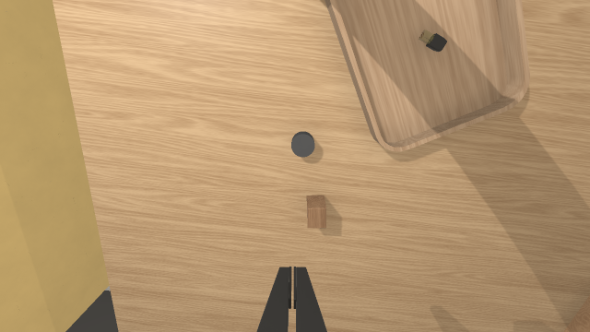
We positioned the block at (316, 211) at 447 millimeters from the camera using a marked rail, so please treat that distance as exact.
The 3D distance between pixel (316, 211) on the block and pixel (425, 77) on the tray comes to 308 millimeters.
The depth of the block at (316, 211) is 447 millimeters.
